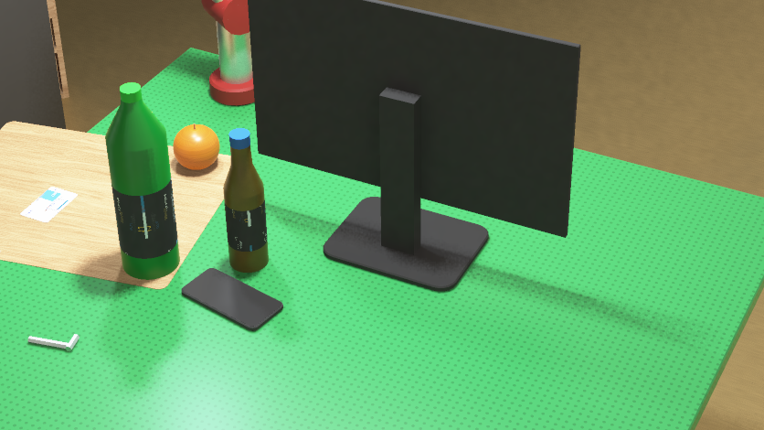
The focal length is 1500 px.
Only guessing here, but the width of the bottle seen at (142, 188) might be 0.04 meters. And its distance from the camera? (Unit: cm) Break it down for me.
Physical span ≈ 8.6 cm
Endpoints: (111, 185), (170, 177)
Span in pixels = √((170 − 111)² + (185 − 177)²) = 60 px
Distance from the camera = focal length × physical span ÷ span in pixels = 1500 × 8.6 ÷ 60 = 215.0 cm
